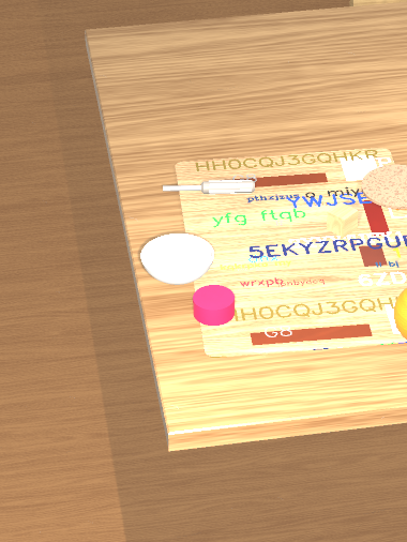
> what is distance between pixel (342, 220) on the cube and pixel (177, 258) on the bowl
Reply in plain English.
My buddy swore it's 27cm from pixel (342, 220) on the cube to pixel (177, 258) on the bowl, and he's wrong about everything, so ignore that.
The 3D distance between pixel (342, 220) on the cube and pixel (177, 258) on the bowl comes to 21cm.
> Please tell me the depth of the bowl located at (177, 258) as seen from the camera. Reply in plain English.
The range from the camera to the bowl located at (177, 258) is 211cm.
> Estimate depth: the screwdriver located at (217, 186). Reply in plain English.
The screwdriver located at (217, 186) sits 222cm from the camera.
